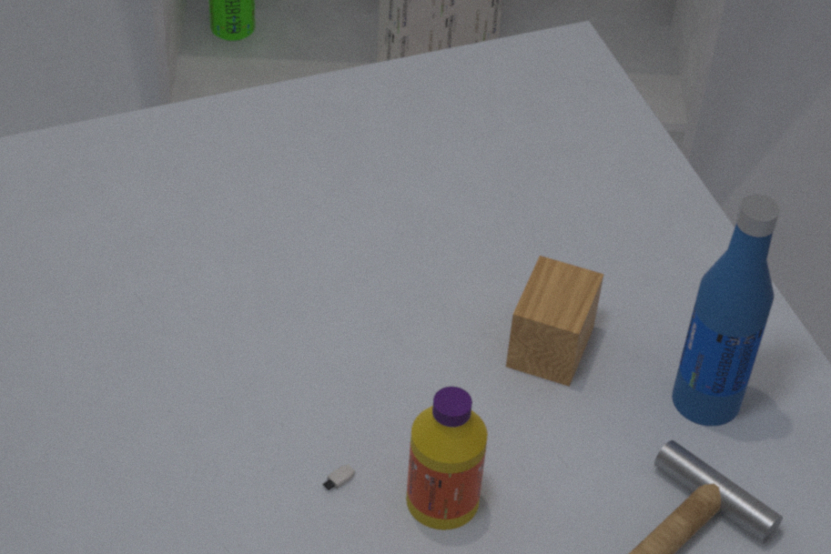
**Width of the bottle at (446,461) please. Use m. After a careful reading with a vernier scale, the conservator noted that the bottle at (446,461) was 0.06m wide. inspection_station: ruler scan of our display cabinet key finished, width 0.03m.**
0.06

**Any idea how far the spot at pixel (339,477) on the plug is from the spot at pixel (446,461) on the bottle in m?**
0.13

